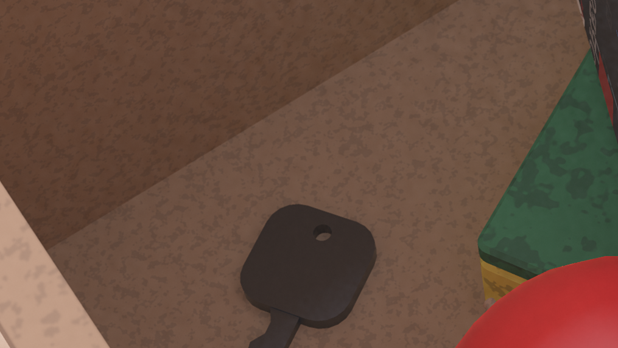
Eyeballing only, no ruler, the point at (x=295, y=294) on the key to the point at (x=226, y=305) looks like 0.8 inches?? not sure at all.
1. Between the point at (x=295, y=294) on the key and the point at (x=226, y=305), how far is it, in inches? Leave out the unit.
0.6
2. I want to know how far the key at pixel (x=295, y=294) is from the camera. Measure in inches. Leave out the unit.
15.6
